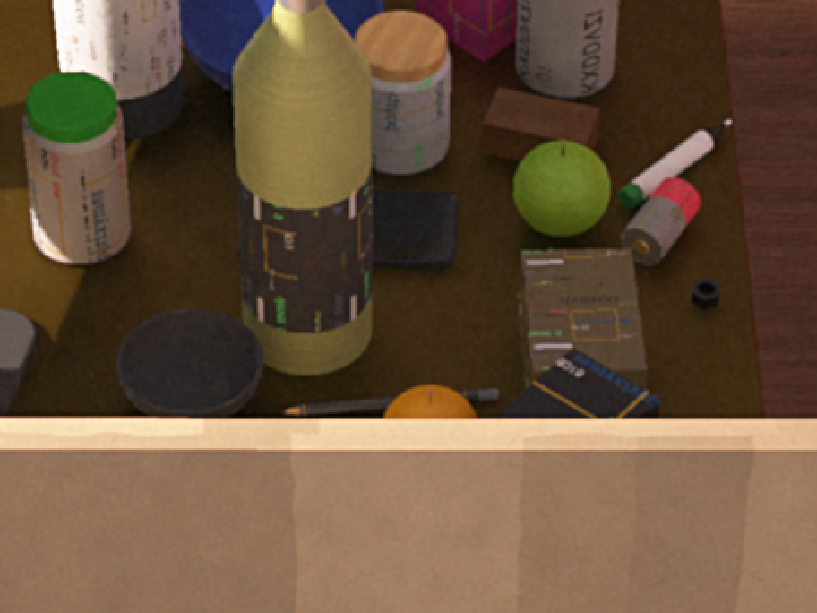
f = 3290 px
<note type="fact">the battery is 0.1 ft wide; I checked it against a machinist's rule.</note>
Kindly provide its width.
0.1 ft
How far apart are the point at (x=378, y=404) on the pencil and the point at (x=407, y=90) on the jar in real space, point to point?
Approximately 0.8 ft
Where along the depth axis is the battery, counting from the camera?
Approximately 7.3 ft
